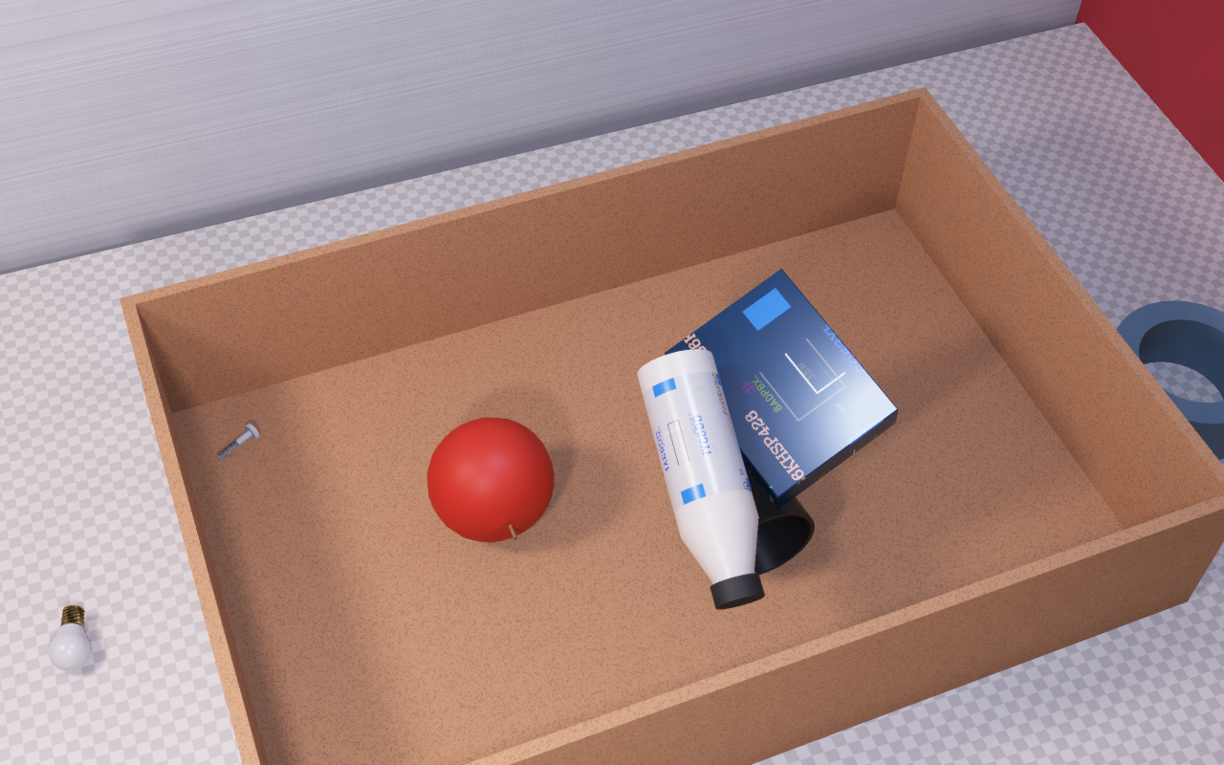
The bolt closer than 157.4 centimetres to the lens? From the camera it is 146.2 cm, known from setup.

yes

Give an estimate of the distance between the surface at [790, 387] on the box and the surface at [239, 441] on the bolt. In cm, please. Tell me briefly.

I get 53.3 centimetres.

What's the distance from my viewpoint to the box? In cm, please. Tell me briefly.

It's 131.1 centimetres away.

